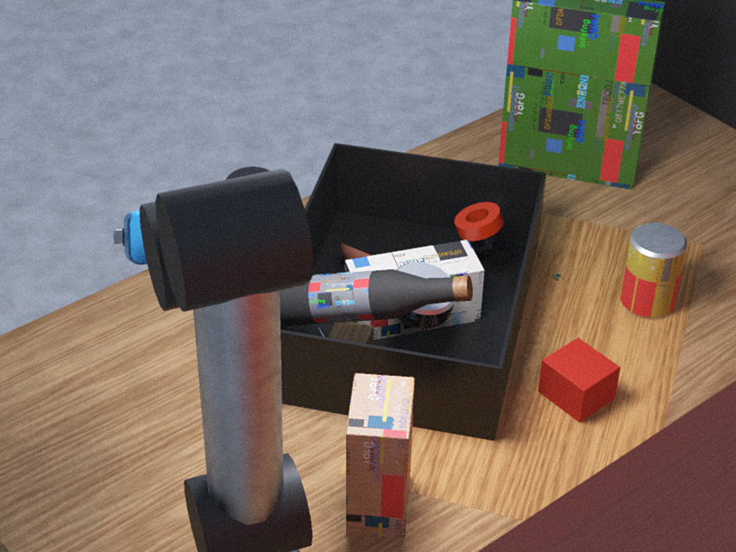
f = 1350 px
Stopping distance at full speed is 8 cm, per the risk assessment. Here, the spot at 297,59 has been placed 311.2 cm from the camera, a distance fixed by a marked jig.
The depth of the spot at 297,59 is 311.2 cm.
